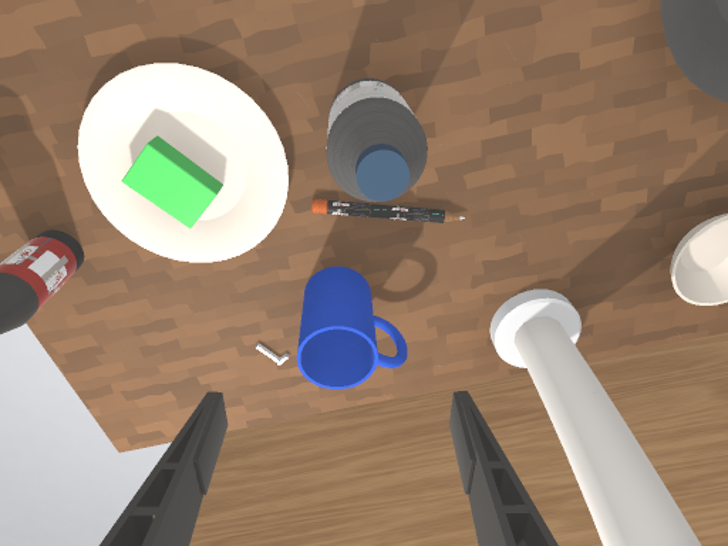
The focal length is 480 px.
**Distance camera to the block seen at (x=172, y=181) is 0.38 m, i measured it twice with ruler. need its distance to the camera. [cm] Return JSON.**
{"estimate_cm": 38}

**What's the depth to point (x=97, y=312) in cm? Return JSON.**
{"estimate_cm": 47.2}

